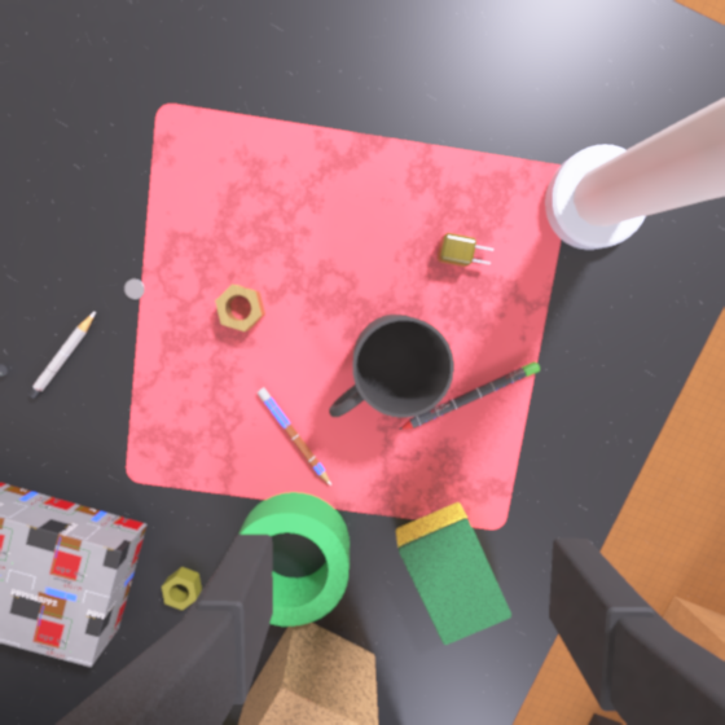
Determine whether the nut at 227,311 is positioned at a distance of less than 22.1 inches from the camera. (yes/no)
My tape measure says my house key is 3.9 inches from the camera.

yes

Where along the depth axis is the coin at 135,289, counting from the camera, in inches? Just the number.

17.9

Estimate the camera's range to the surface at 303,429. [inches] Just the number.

18.7

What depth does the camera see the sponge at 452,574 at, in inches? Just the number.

17.9

